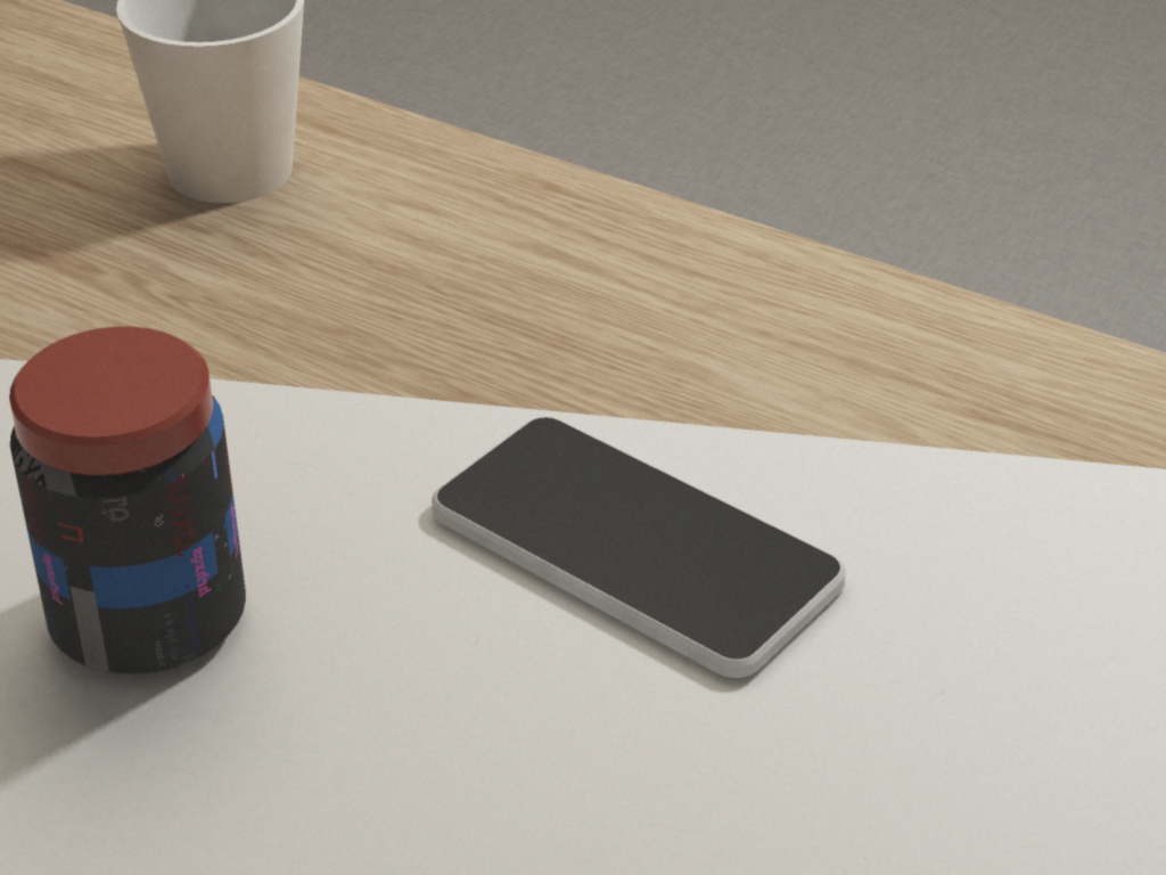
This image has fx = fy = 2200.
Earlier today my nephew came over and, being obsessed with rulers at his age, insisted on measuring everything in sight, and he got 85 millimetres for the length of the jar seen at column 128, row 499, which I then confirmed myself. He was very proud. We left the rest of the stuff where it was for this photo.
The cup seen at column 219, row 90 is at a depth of 689 millimetres.
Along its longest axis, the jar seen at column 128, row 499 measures 85 millimetres.
